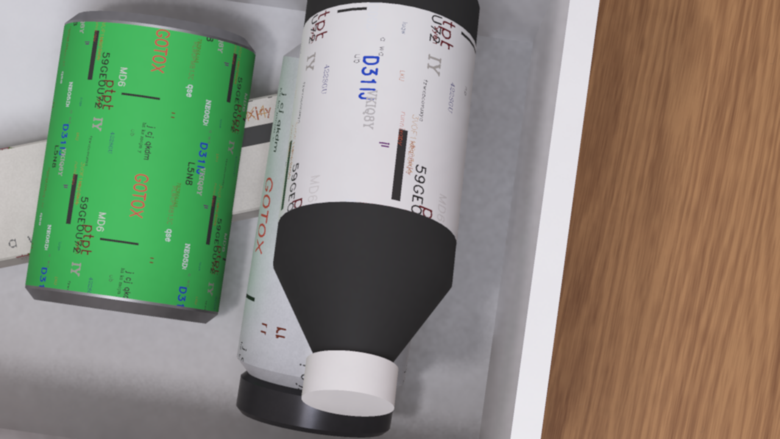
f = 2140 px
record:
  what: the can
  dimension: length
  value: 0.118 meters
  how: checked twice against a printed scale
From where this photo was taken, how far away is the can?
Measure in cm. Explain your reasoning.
Real size = 11.8 cm (your figure)
Edges: (119, 312), (162, 17)
Size in the image = √((162 − 119)² + (312 − 17)²) = 298 px
Distance = focal length × real size ÷ size in the image = 2140 × 11.8 ÷ 298 = 84.7 cm
